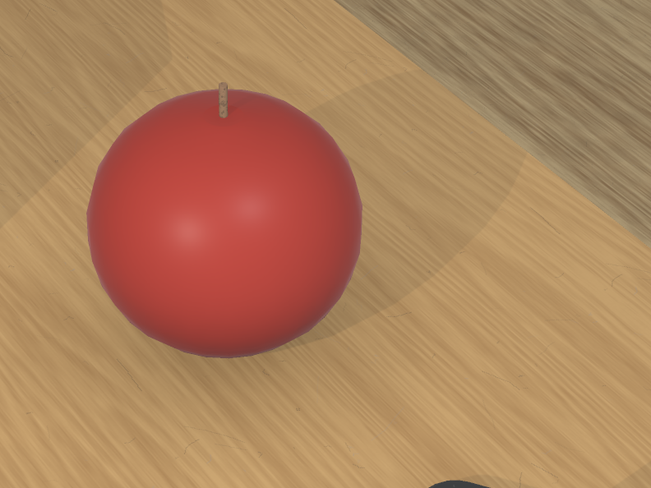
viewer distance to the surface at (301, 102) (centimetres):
79.7
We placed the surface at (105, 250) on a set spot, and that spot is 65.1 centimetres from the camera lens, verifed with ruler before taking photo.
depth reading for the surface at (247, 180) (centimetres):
63.6
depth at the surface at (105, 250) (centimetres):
65.1
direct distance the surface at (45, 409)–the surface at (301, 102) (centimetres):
18.1
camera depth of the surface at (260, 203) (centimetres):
63.5
